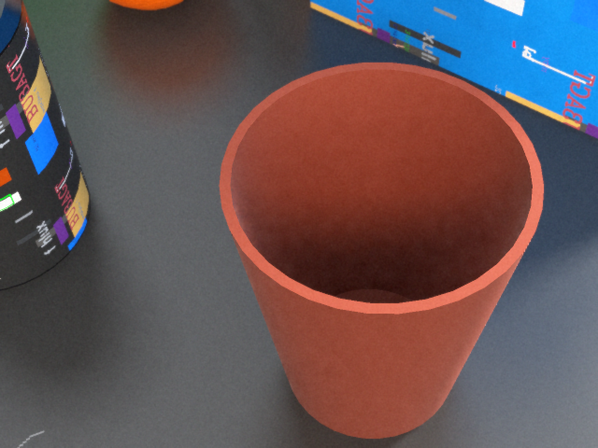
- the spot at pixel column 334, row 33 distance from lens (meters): 0.439
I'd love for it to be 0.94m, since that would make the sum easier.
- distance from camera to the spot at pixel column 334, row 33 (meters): 0.439
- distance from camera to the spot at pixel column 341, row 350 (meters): 0.251
